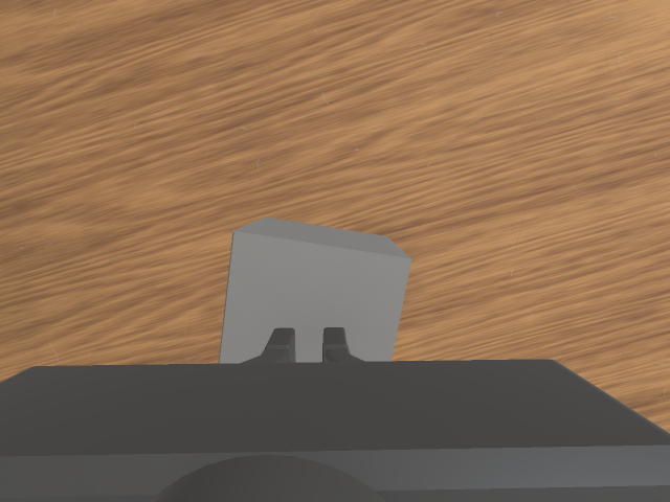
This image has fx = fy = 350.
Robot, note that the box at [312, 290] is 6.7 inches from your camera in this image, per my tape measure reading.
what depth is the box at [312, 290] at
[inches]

6.7 inches

